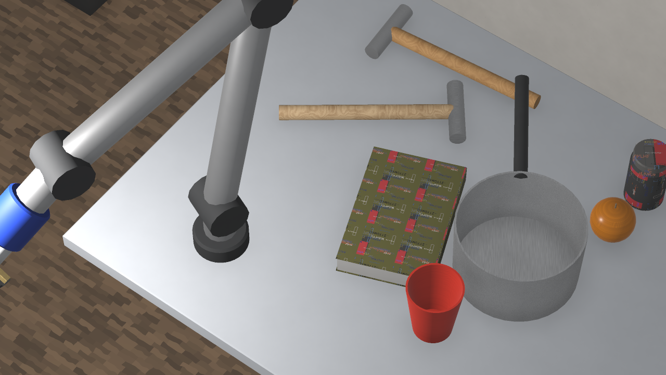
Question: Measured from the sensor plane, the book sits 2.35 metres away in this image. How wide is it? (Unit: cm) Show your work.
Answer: Depth = 235.0 cm (given)
Opposite edges: (354, 204), (449, 233)
Size in pixels = sqrt((449 - 354)^2 + (233 - 204)^2) = 99 px
Focal length: about 1980 px
Actual size = depth * size in pixels / focal length = 235.0 * 99 / 1980 = 11.8 cm
